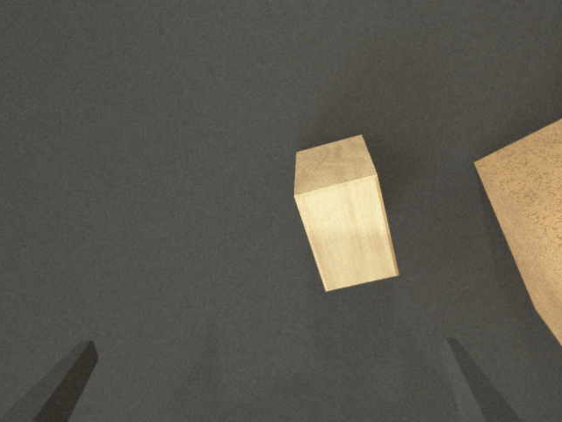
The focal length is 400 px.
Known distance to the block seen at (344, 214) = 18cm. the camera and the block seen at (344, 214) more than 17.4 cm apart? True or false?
True
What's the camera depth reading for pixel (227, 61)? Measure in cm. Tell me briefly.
The camera is 20.7 cm from pixel (227, 61).
